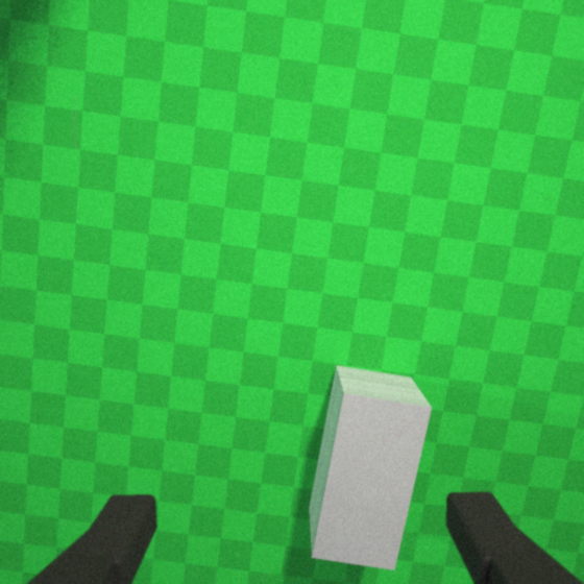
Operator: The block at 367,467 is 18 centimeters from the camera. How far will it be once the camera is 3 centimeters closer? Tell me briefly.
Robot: That comes to 15 centimeters.
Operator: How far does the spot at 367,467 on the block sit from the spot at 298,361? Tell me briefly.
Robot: Straight line: 5 centimeters.
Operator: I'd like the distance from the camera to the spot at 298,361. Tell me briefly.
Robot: 20.6 centimeters from the camera.
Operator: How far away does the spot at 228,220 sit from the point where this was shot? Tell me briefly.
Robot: That's 19.6 centimeters.
